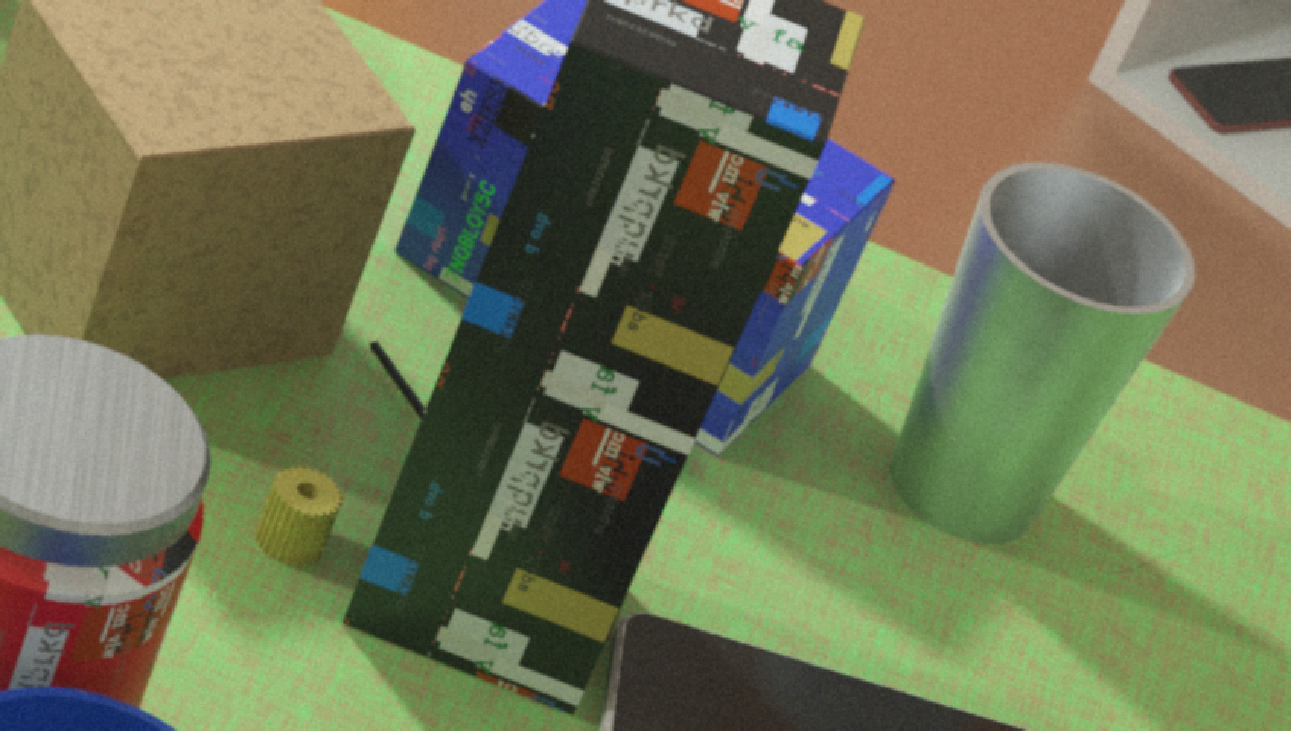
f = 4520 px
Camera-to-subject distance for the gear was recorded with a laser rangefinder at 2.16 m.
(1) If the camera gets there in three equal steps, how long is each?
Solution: 0.72 m
